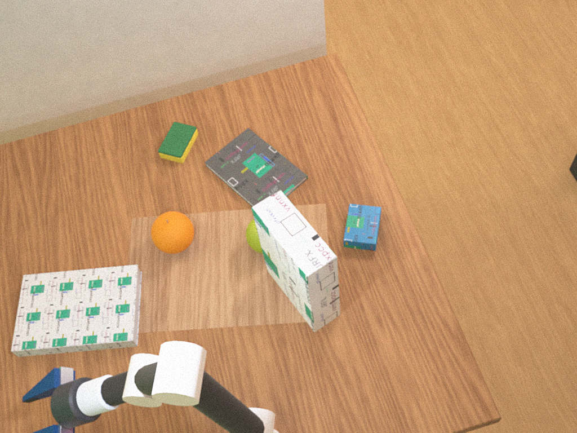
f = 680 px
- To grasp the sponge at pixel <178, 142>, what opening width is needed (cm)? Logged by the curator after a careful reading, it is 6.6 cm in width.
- 6.6 cm
